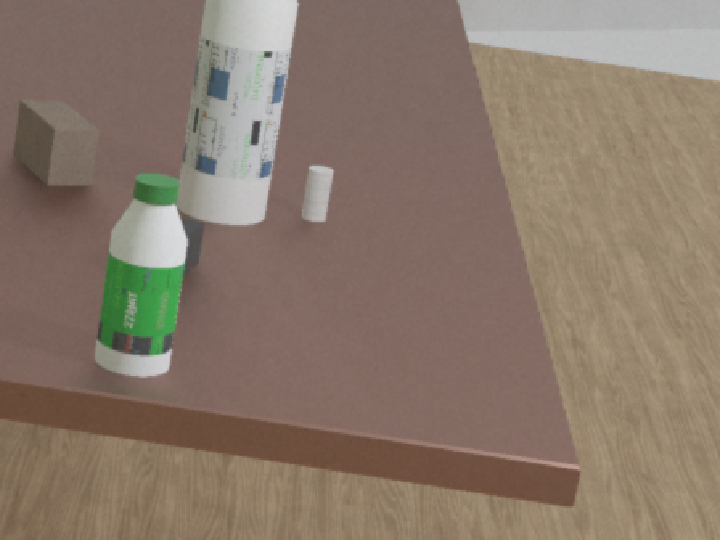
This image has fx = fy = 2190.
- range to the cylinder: 6.1 ft
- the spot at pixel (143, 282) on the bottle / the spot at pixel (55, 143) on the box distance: 1.4 ft
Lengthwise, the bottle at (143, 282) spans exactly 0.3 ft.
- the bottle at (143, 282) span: 0.3 ft
